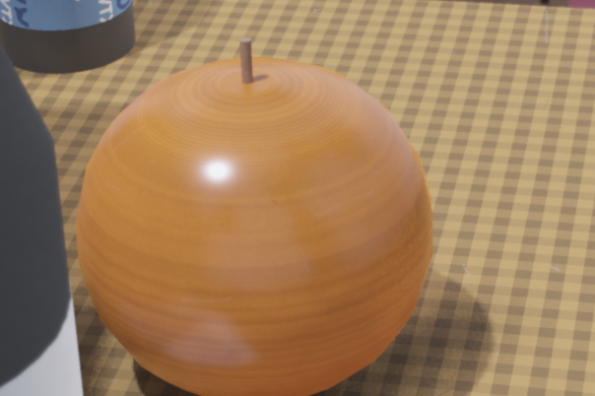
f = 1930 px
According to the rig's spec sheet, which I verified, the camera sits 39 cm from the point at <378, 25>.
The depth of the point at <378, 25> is 39 cm.
